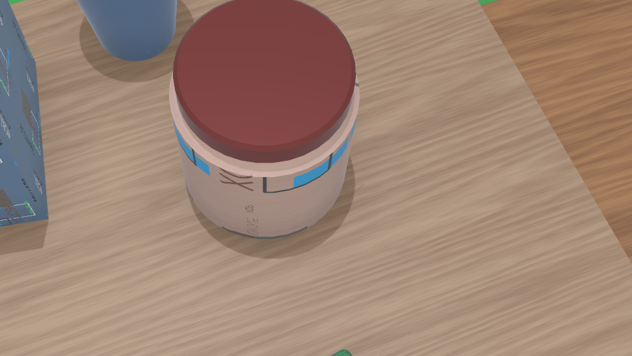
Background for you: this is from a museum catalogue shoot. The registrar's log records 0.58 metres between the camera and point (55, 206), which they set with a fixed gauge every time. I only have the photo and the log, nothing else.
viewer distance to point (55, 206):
0.58 metres
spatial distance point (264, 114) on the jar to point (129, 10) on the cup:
0.15 metres
